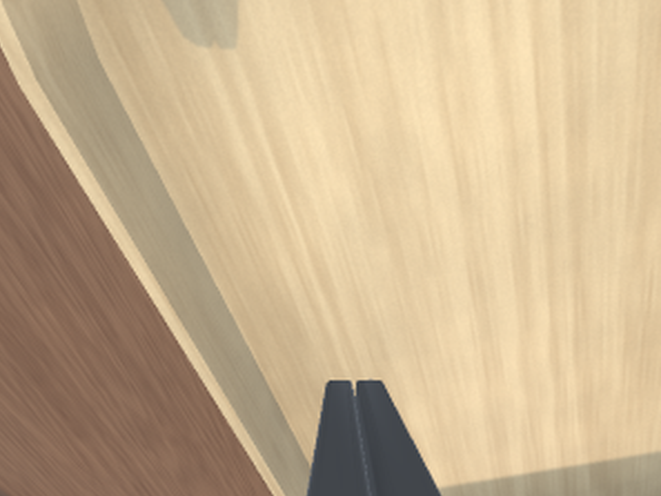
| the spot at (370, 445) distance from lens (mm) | 75 |
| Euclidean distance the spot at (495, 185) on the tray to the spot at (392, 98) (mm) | 36 |
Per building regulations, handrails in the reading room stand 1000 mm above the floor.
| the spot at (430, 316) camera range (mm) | 151 |
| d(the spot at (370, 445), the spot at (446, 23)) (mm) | 93 |
